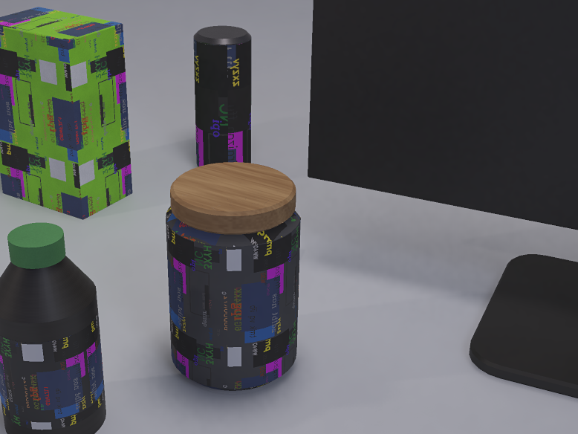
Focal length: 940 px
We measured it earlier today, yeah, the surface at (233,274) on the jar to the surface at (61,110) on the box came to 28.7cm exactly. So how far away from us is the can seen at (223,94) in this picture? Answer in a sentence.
Seen from the camera, the can seen at (223,94) lies at a depth of 83.7cm.
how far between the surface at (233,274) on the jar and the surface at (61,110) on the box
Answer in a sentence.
The distance from the surface at (233,274) on the jar to the surface at (61,110) on the box is 28.7cm.
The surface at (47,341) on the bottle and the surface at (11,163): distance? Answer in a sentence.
Taking depth into account, the surface at (47,341) on the bottle and the surface at (11,163) are 34.9cm apart.
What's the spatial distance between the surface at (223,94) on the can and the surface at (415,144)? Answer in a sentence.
Going straight from the surface at (223,94) on the can to the surface at (415,144) covers 25cm.
